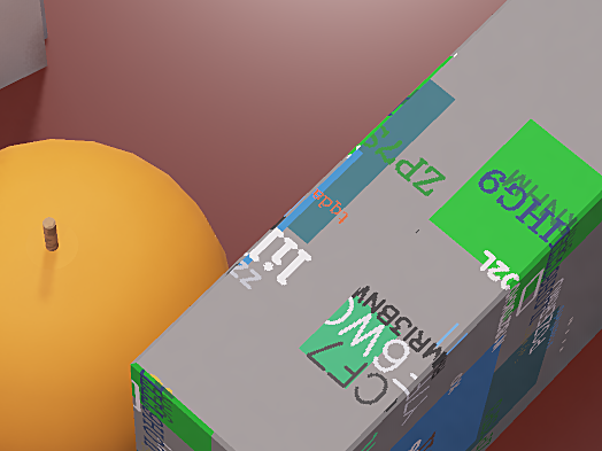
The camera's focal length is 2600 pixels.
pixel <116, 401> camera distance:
500 mm
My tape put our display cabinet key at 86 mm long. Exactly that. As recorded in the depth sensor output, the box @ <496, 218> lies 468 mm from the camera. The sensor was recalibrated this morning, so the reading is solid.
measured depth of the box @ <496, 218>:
468 mm
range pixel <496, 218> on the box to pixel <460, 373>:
30 mm
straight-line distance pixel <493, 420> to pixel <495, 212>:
81 mm
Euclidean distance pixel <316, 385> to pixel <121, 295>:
60 mm
